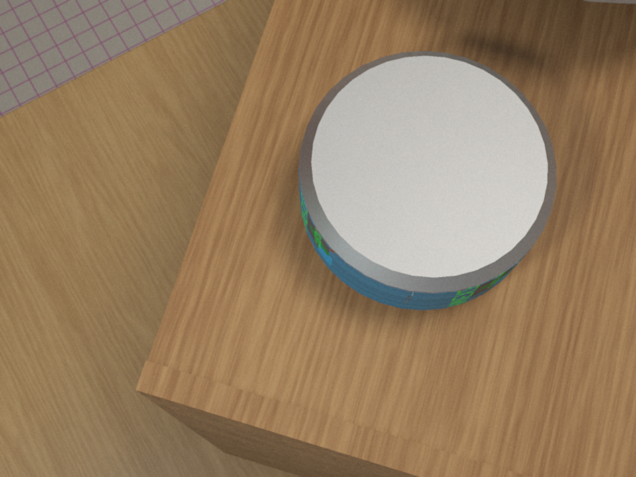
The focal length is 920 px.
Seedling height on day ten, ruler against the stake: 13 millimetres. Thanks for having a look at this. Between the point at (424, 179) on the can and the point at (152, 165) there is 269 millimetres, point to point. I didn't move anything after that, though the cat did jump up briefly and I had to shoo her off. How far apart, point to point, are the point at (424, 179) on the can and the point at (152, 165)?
The answer is 269 millimetres.
